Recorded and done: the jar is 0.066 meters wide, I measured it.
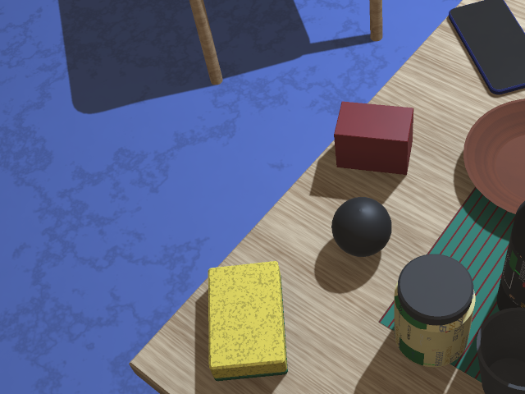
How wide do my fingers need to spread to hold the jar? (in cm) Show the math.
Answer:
Actual span = 6.6 cm (from the question)
Answer: 6.6 cm
